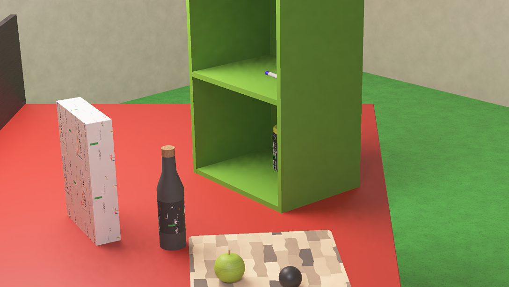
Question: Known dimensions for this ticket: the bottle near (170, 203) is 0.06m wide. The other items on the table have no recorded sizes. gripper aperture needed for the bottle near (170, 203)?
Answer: 0.06m.

